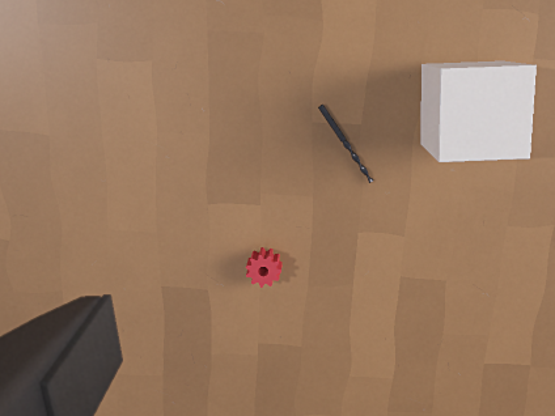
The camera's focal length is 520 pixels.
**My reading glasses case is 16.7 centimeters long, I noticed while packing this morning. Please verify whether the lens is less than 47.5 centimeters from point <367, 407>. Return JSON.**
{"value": true}

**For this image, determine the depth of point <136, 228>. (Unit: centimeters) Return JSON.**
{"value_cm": 30.6}

